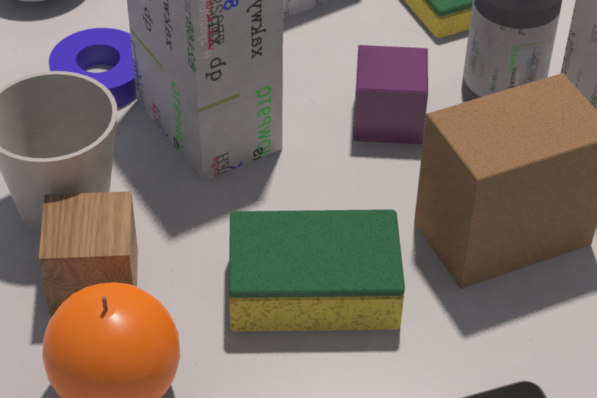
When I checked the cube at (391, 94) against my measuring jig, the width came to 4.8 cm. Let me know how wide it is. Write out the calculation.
Actual size: about 4.8 cm (from the question)
There's nothing to calculate: the width is 4.8 cm.
